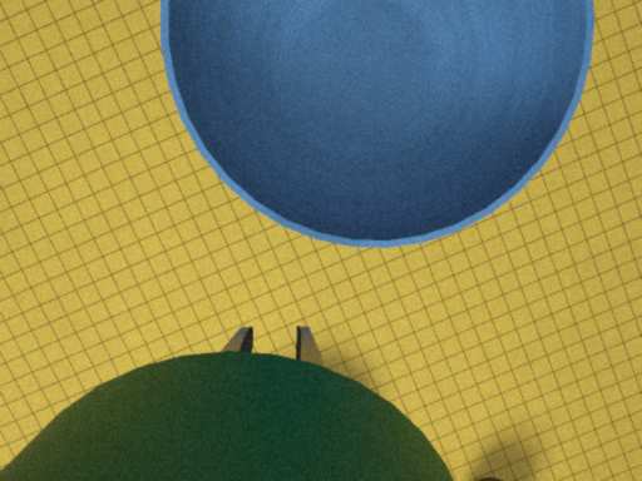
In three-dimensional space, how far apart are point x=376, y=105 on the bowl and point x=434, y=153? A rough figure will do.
approximately 4 centimetres

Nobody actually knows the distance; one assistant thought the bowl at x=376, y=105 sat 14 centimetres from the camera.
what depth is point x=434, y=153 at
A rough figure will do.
approximately 22 centimetres

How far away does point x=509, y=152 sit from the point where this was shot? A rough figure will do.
approximately 19 centimetres

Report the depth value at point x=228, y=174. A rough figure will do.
approximately 18 centimetres

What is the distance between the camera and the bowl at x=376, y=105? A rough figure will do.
approximately 22 centimetres

